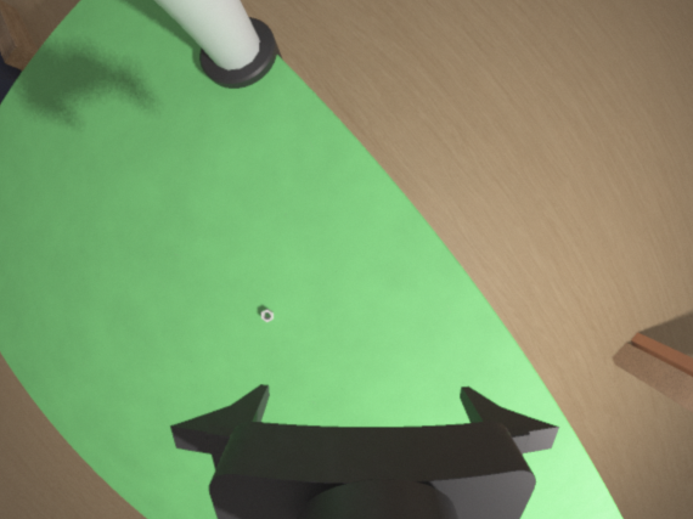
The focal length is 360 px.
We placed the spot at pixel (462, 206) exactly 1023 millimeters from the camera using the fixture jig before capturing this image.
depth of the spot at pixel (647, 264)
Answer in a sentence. It's 1058 millimeters away.
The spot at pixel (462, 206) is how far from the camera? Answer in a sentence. You said it's 1023 millimeters.
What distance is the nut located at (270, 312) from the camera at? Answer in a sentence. The camera is 325 millimeters from the nut located at (270, 312).
